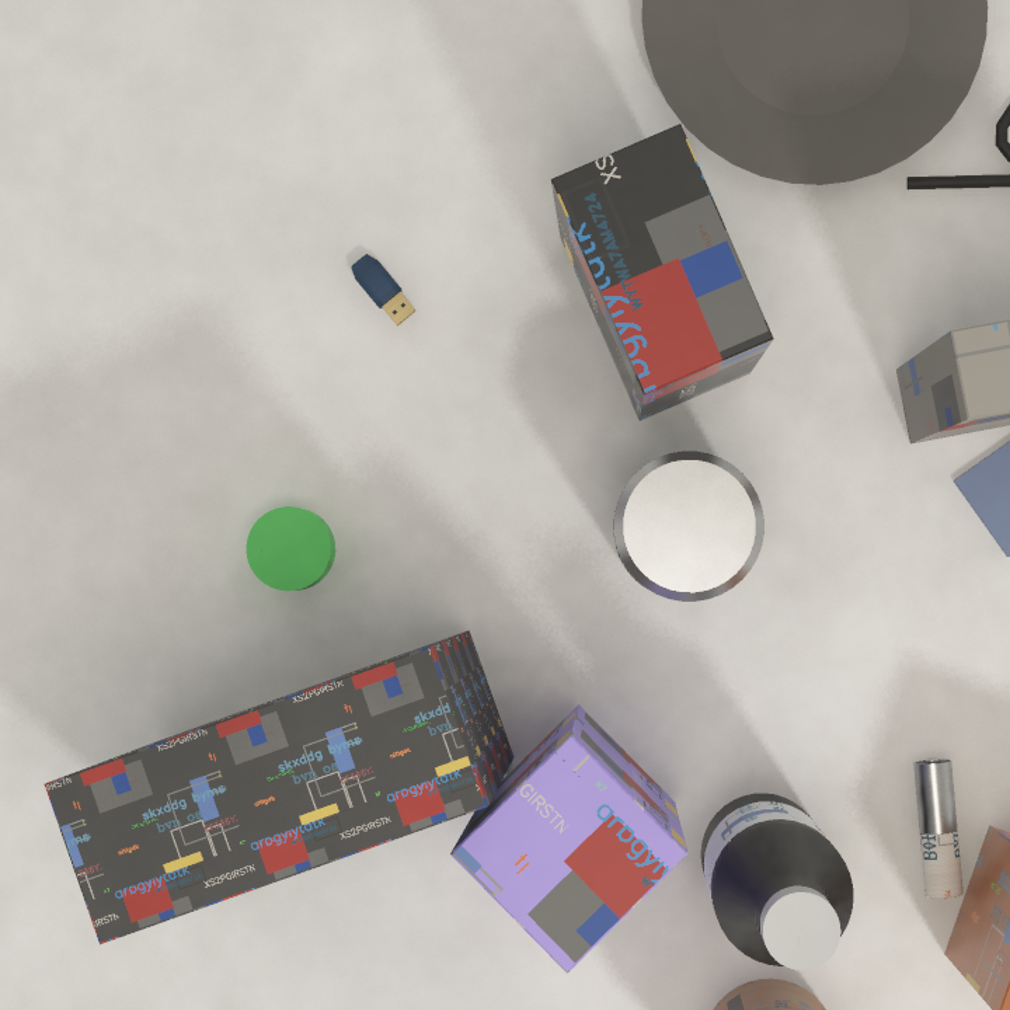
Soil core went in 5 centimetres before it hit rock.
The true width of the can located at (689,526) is 6.5 centimetres.
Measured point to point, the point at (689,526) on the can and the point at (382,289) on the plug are 21.9 centimetres apart.
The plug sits 108.8 centimetres from the camera.
